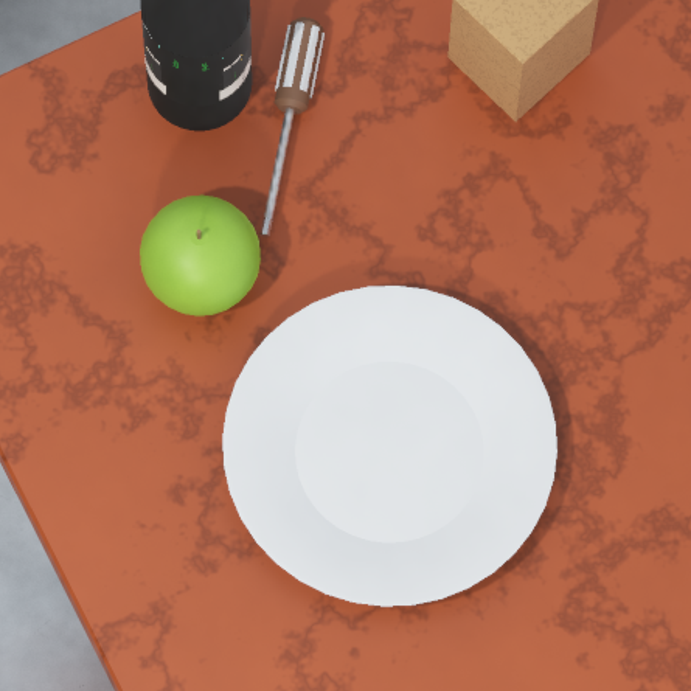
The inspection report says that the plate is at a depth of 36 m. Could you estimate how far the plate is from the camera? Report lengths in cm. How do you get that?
36 m can't be right, so I'll go by the picture.
Real size ≈ 18.3 cm
Edge pixels: (242, 372), (537, 519)
Apparent size = √((537 − 242)² + (519 − 372)²) = 330 px
Focal length ≈ 4730 px
Depth = focal length × real size / apparent size = 4730 × 18.3 / 330 = 262.3 cm
